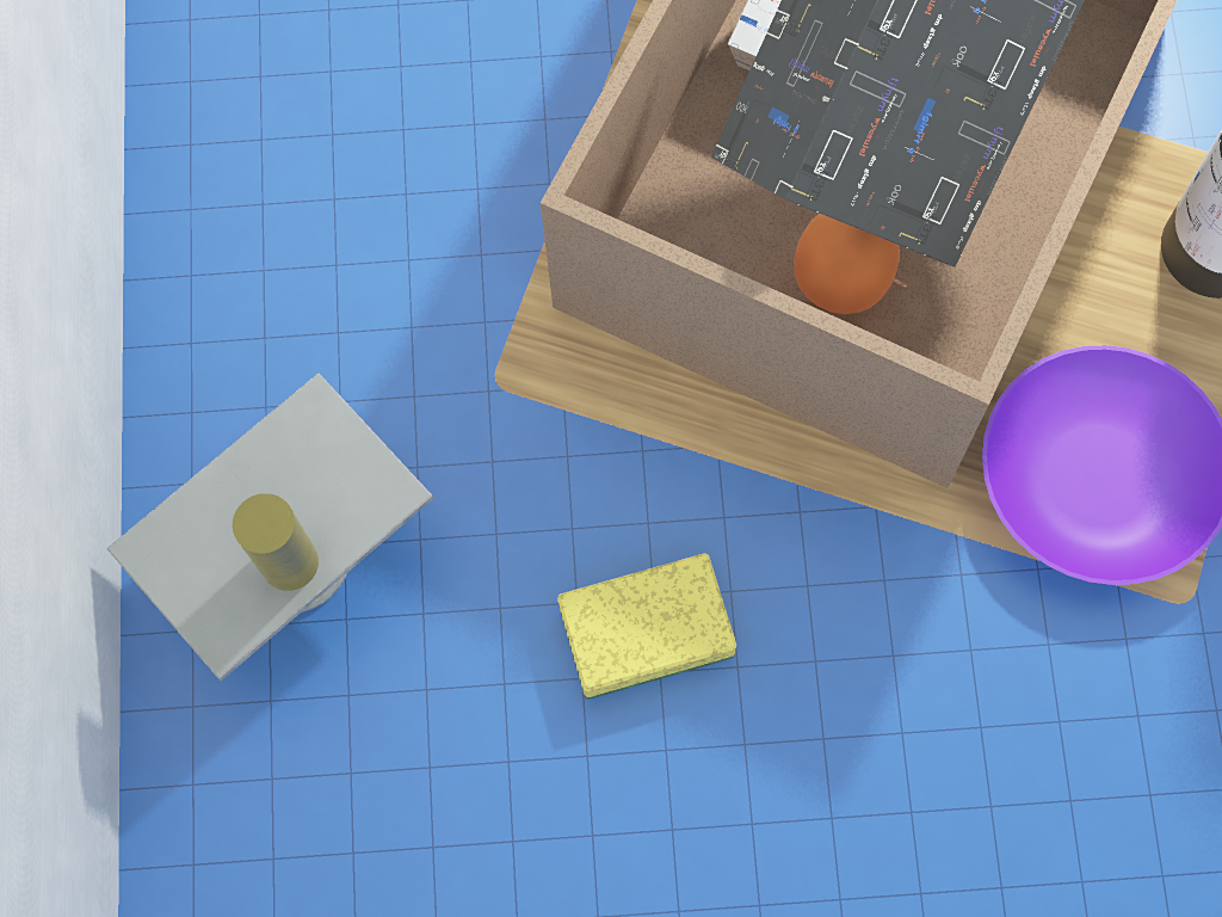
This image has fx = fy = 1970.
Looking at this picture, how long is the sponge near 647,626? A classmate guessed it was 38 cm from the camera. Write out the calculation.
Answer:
Distance ≈ 127.5 cm
Edge pixels: (570, 647), (723, 604)
Size in the image = √((723 − 570)² + (647 − 604)²) = 159 px
True size = distance × size in the image ÷ focal length = 127.5 × 159 ÷ 1970 = 10.3 cm
